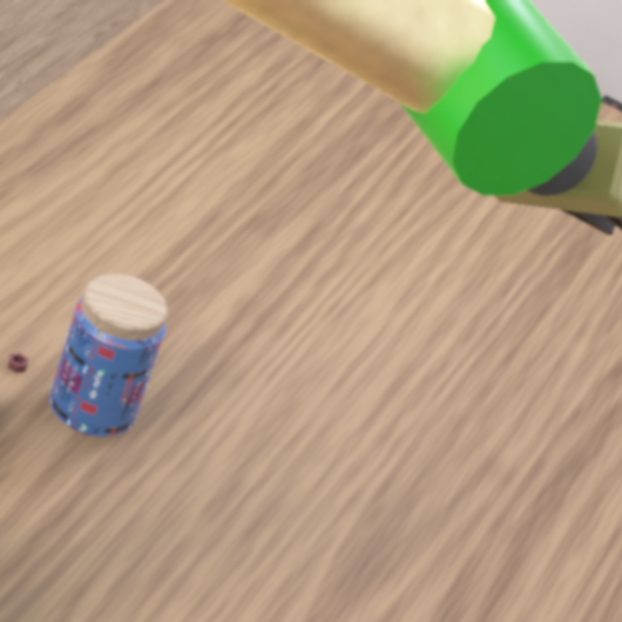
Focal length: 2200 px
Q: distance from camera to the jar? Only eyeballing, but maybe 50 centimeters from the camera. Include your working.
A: True size ≈ 7.3 cm
Endpoints: (66, 341), (150, 369)
Apparent size = √((150 - 66)² + (369 - 341)²) = 89 px
Distance = focal length × true size / apparent size = 2200 × 7.3 / 89 = 180.4 cm
